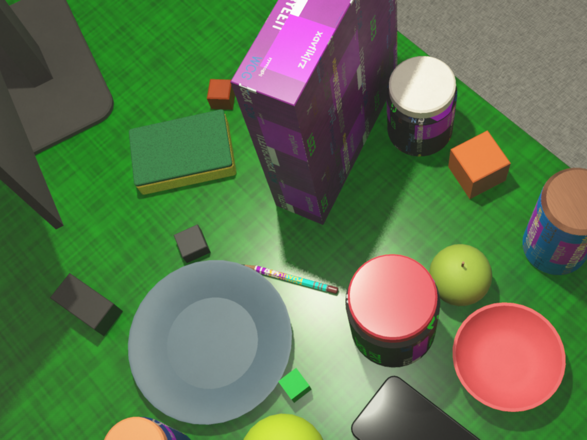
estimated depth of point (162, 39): 97 centimeters.
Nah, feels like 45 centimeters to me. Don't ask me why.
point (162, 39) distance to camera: 97 centimeters.
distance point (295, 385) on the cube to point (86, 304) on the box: 23 centimeters.
